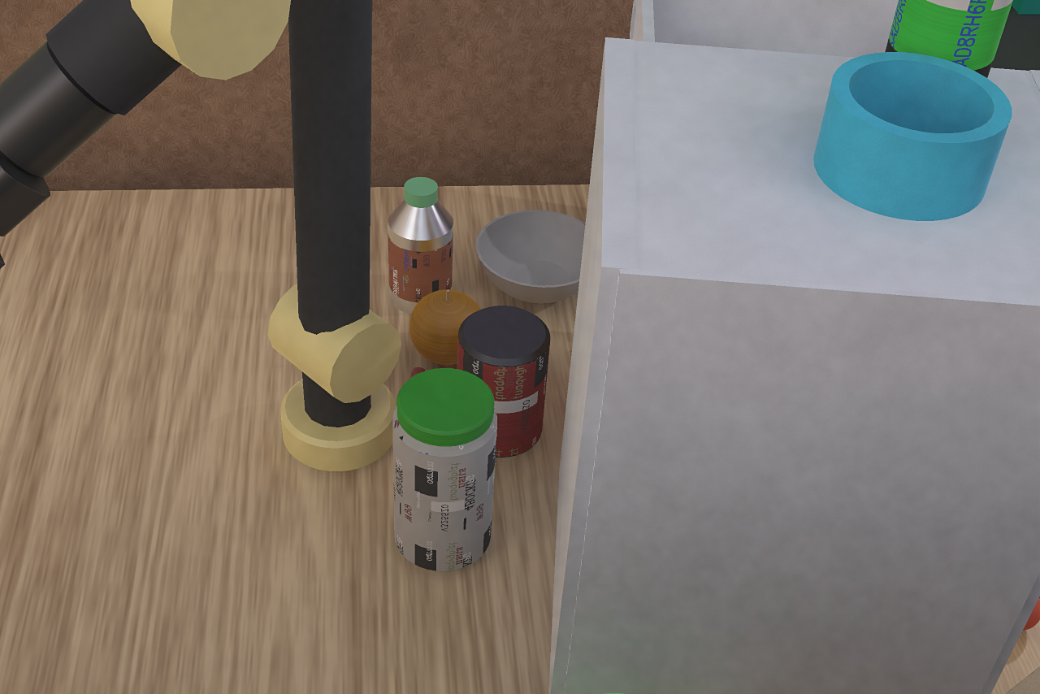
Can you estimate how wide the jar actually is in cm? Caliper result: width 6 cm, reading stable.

6 cm

